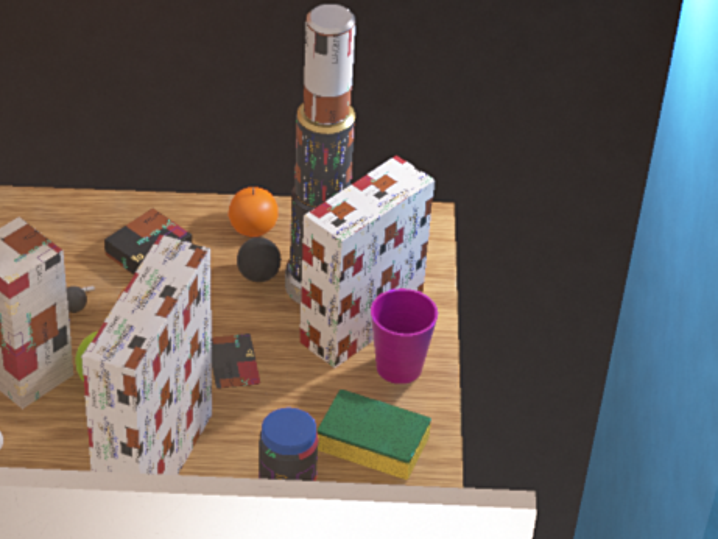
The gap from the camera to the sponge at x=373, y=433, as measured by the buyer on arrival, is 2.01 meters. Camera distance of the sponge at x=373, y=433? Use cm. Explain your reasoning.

Depth ≈ 201.0 cm (as stated)
No estimate is needed, so the answer is 201.0 cm.
